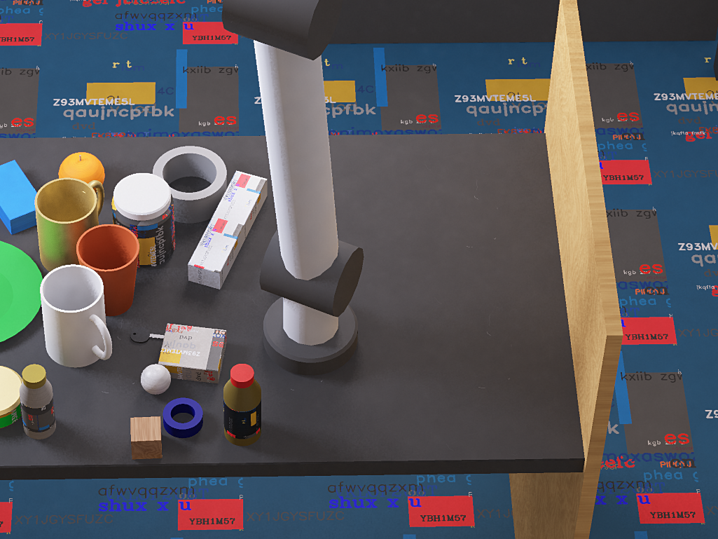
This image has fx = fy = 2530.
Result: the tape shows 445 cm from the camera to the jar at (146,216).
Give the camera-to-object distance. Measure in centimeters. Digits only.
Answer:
445
